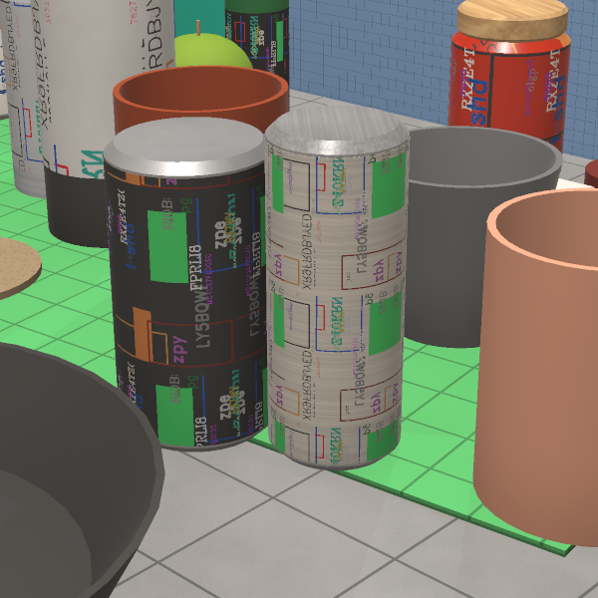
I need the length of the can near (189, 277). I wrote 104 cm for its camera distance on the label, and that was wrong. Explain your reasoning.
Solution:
Depth ≈ 56.2 cm
Edge pixels: (183, 118), (187, 451)
Size in the image = sqrt((187 - 183)^2 + (451 - 118)^2) = 333 px
Focal length ≈ 1410 px
Physical size = depth * size in the image / focal length = 56.2 * 333 / 1410 = 13.3 cm
